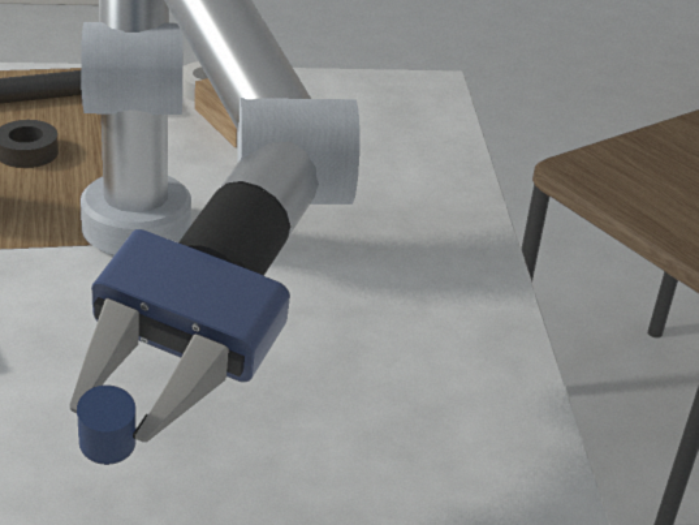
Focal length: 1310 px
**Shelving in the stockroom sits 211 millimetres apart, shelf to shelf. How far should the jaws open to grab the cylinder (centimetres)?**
The cylinder: about 3cm.

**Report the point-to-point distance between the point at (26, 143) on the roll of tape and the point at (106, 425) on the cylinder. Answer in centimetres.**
It's about 54.7cm.

